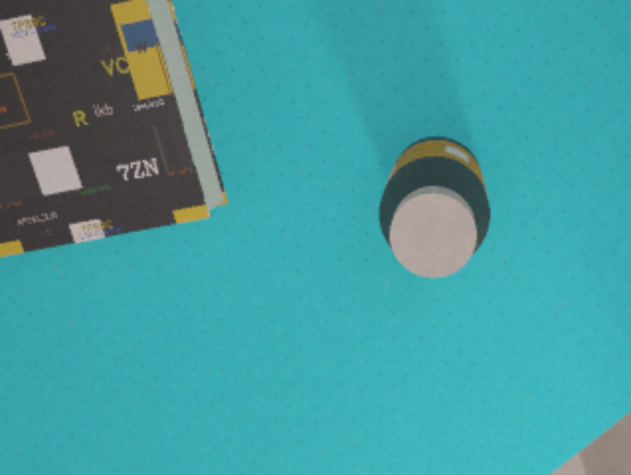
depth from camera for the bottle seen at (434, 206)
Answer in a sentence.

Measured from the camera, the bottle seen at (434, 206) is 25.8 cm away.

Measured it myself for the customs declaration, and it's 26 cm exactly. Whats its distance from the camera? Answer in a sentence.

The bottle seen at (434, 206) is at a depth of 26 cm.

